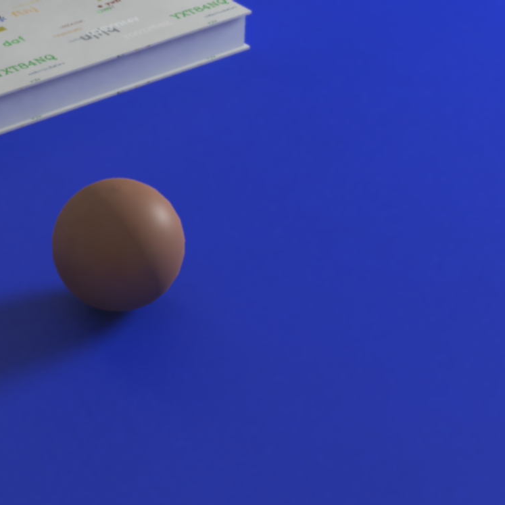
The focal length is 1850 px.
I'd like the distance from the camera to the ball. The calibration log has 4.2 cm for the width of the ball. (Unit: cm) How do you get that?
Actual span = 4.2 cm, as given
Edges: (71, 291), (164, 198)
Apparent span = sqrt((164 - 71)^2 + (291 - 198)^2) = 132 px
Depth = focal length * actual span / apparent span = 1850 * 4.2 / 132 = 58.9 cm
